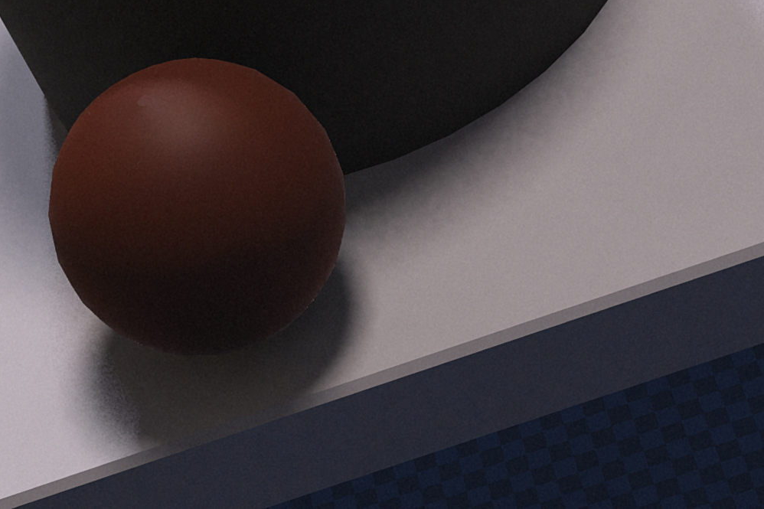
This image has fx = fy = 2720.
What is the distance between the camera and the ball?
About 577 mm

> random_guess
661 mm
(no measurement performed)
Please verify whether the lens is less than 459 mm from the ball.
No

